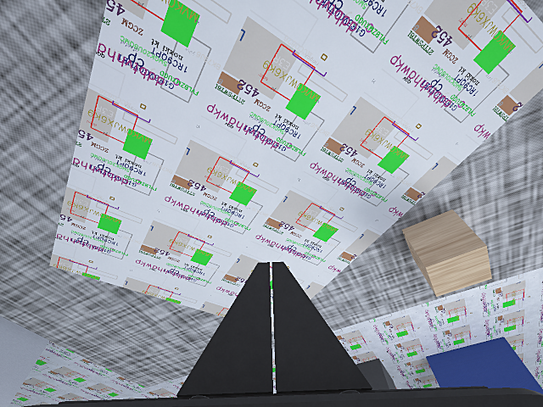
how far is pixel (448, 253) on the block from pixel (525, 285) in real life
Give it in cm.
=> 175.8
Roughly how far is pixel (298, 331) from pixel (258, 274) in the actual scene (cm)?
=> 2.8
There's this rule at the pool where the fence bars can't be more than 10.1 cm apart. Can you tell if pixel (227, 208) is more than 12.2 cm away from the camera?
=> Yes
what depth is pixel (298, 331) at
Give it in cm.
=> 8.7
